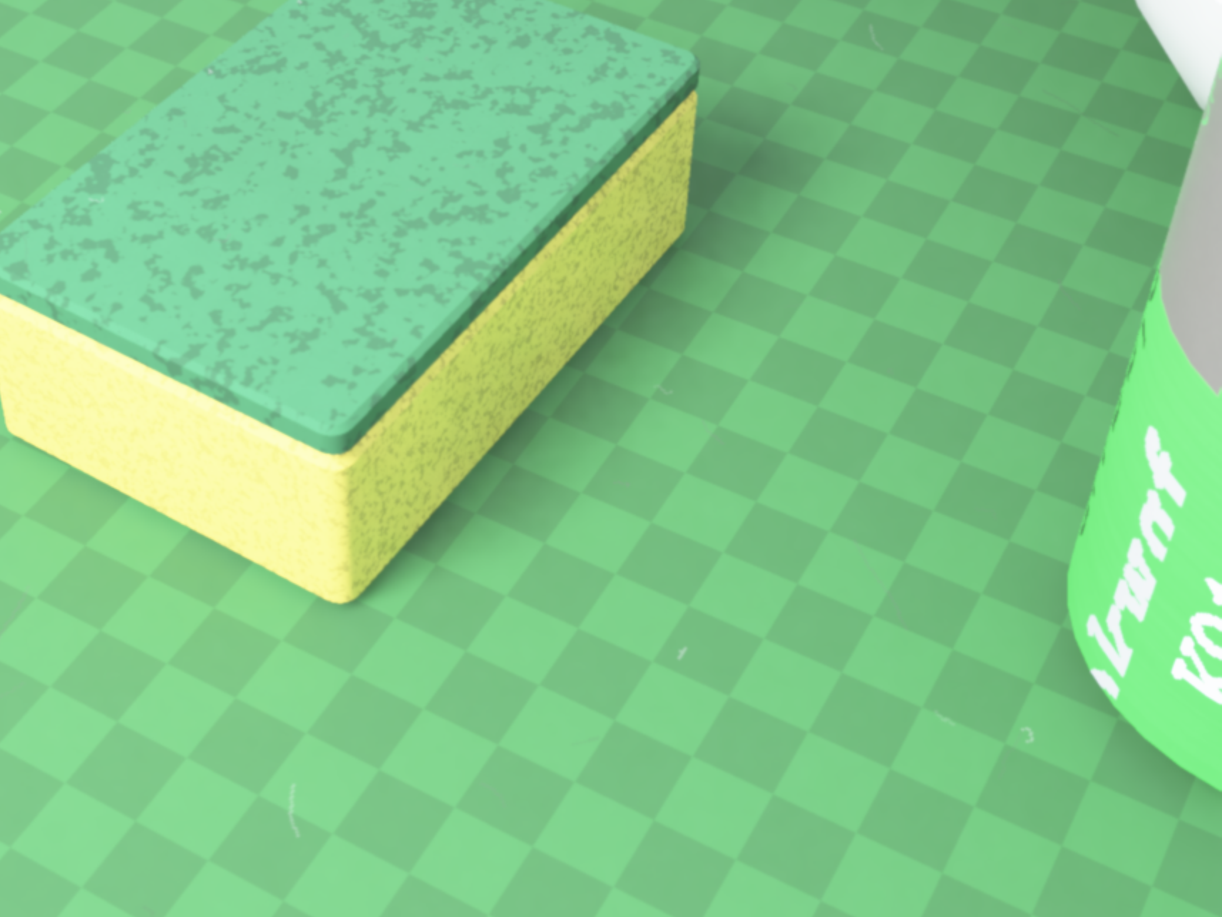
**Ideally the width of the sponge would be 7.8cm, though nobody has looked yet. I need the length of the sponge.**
11.3cm

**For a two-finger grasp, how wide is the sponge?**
7.7cm

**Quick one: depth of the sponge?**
32.6cm

